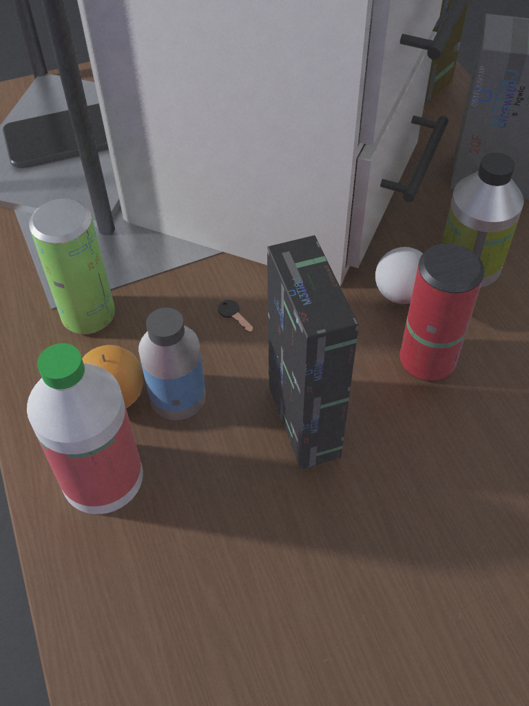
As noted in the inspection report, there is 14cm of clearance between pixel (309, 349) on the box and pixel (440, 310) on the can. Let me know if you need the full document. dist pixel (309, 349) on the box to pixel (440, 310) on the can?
I get 14cm.
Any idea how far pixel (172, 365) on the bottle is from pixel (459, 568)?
It comes to 24.8cm.
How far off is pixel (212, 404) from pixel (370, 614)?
Straight line: 20.4cm.
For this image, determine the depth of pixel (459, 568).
56.9cm.
